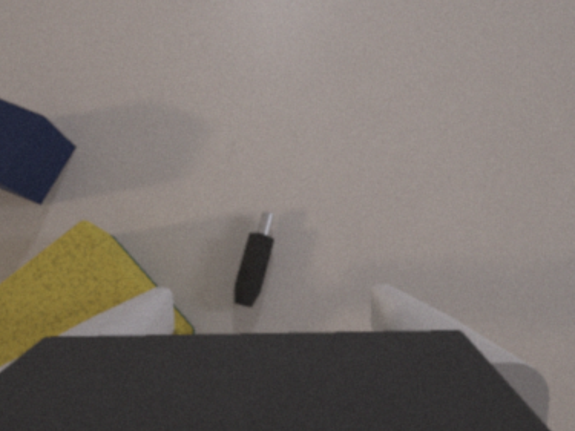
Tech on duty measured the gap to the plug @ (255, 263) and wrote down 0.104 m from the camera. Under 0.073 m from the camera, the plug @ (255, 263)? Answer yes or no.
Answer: No
